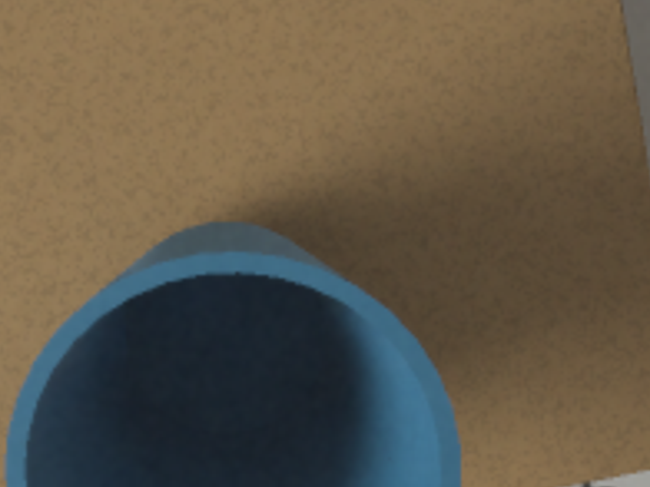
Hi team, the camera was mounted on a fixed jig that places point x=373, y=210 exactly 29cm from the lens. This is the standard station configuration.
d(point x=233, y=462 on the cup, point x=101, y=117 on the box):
7cm
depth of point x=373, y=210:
29cm
